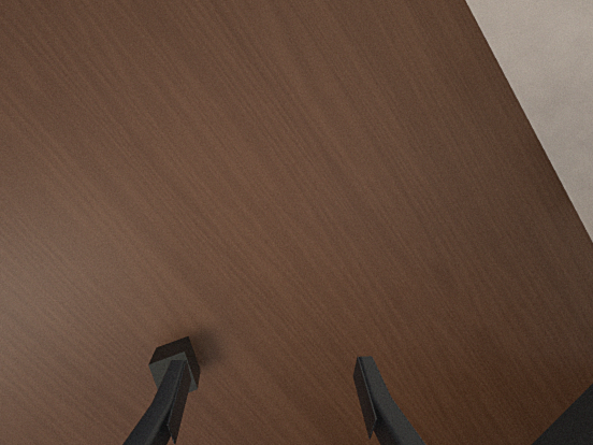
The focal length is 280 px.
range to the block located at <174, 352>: 0.275 m
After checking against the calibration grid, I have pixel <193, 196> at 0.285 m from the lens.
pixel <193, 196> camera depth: 0.285 m
